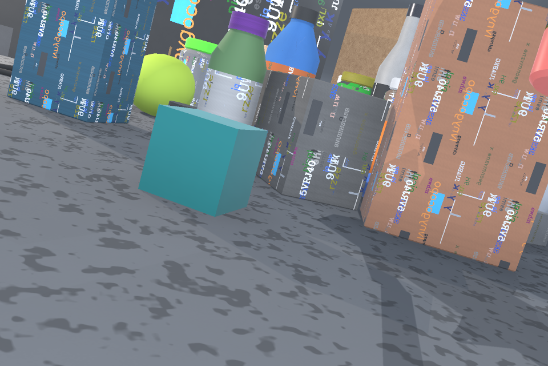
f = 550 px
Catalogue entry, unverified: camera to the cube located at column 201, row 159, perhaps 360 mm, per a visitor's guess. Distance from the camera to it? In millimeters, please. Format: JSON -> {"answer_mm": 268}
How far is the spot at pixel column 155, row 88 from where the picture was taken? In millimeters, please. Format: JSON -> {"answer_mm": 602}
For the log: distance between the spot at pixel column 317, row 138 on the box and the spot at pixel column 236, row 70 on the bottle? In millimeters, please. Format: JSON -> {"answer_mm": 88}
